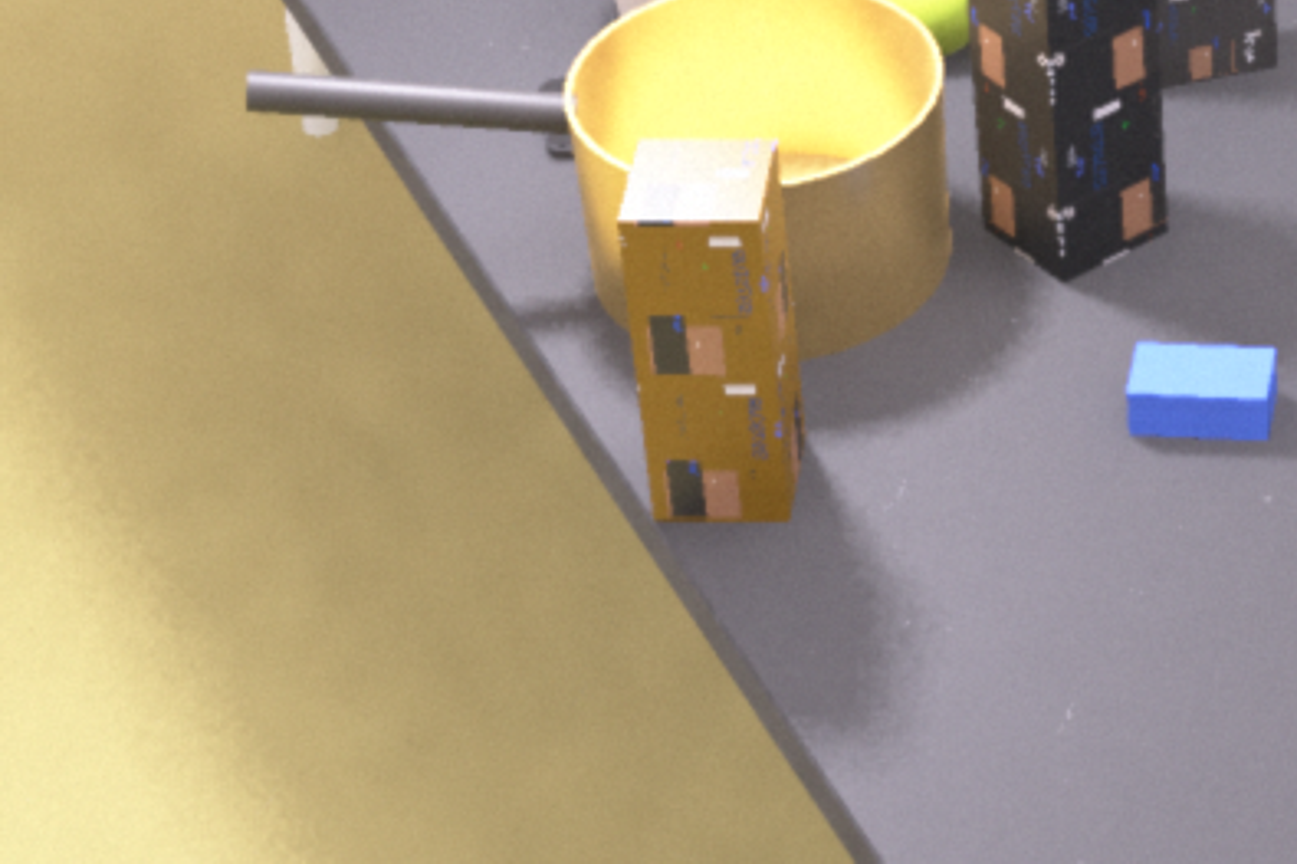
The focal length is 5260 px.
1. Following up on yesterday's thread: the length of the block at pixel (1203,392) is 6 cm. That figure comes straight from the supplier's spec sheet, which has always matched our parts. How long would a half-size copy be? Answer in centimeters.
3
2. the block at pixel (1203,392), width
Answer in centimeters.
4
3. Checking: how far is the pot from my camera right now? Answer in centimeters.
230
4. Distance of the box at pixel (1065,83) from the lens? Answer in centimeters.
218
